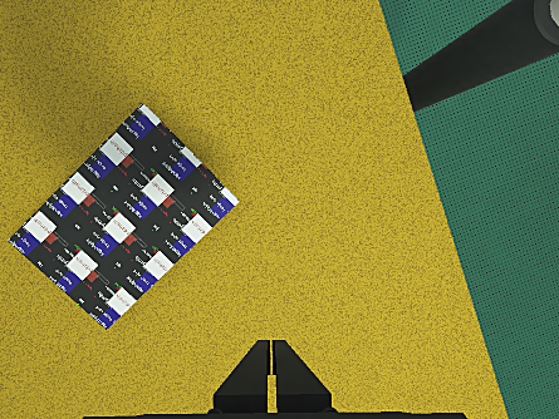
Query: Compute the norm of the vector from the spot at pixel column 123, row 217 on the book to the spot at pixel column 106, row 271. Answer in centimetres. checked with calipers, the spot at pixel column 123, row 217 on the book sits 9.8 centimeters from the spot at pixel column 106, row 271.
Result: 9.8 centimeters
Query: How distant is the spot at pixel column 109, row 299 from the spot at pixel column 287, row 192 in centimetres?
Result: Approx. 35.3 centimeters
